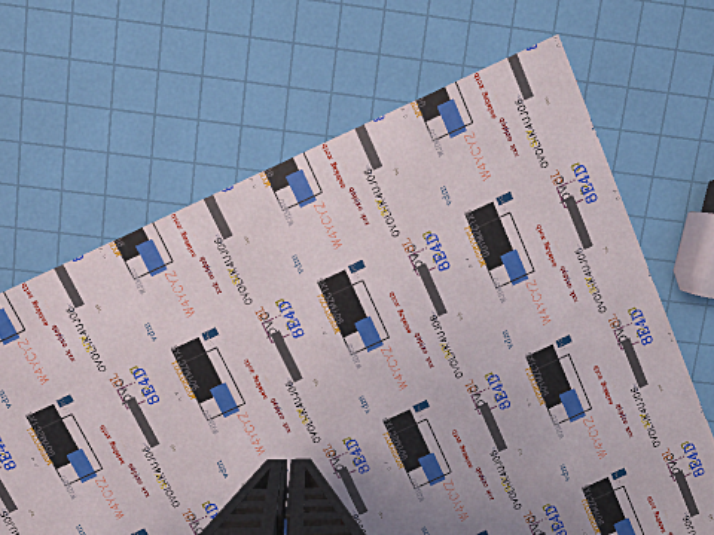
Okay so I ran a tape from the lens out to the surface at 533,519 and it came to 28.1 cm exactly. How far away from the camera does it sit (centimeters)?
It's 28.1 cm, as stated.

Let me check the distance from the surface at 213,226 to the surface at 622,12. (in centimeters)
17.3 cm

